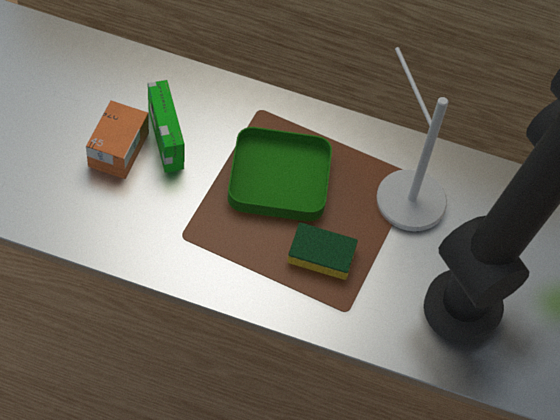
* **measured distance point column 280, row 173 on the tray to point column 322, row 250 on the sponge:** 0.7 feet
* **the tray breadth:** 0.6 feet
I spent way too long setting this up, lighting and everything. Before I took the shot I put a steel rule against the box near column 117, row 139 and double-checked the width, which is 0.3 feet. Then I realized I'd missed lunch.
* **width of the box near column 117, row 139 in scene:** 0.3 feet
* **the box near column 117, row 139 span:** 0.4 feet
